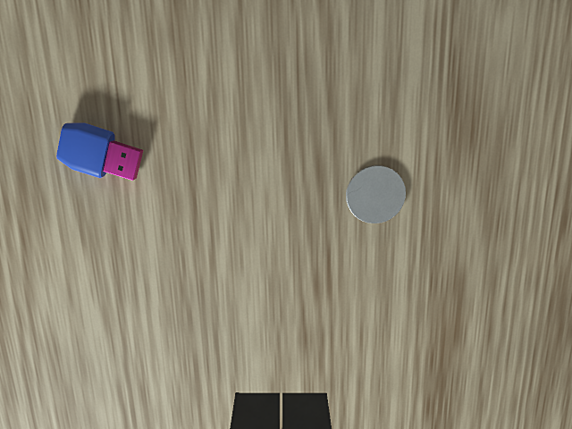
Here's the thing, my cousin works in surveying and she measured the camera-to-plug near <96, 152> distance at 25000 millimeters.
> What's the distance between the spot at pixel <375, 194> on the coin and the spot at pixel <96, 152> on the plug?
109 millimeters
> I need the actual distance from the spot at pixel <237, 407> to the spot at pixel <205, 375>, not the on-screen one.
94 millimeters
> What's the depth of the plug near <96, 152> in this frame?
About 166 millimeters, going by the photo. Is 25000 millimeters a typo?
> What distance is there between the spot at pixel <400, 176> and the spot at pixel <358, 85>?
40 millimeters
